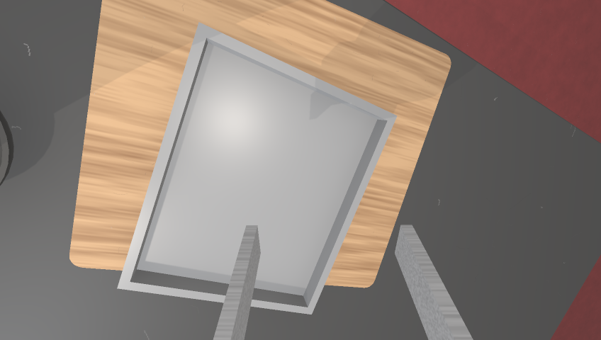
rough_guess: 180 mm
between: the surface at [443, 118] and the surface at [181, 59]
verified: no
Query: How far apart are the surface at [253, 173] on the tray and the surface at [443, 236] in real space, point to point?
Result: about 229 mm
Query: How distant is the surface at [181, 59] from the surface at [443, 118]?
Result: about 240 mm
